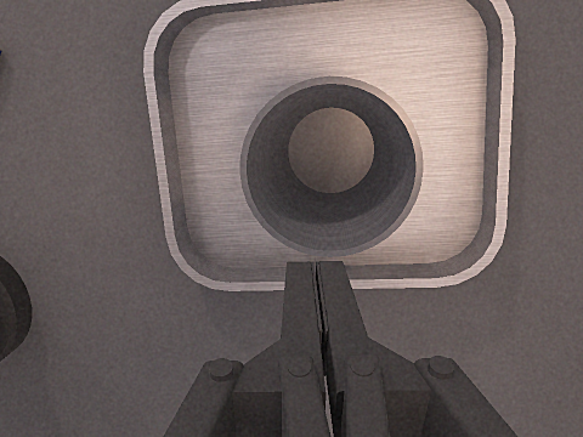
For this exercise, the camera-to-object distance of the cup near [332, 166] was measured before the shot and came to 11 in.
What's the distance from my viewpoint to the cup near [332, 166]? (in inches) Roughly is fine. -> 11 in.
